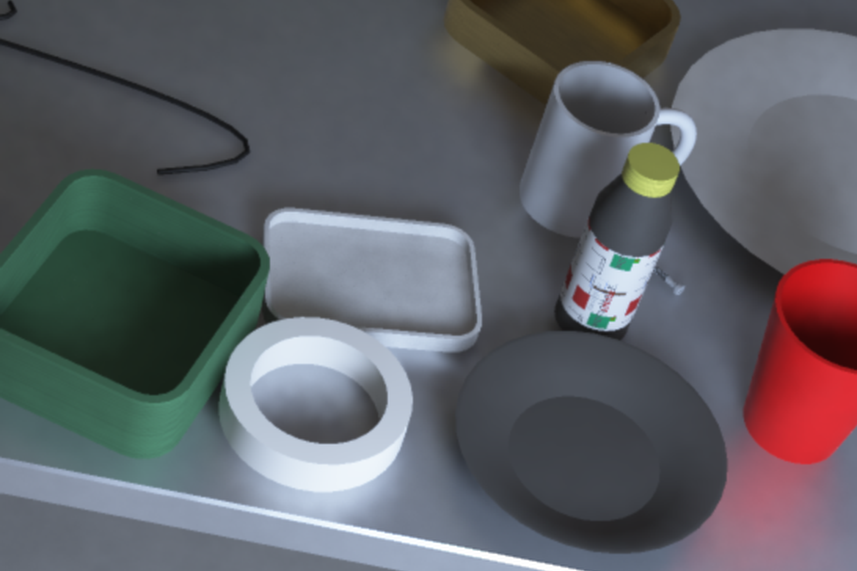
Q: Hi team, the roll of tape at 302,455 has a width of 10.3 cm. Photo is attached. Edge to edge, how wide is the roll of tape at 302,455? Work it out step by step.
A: Actual size = 10.3 cm (as stated)
So the width is 10.3 cm.
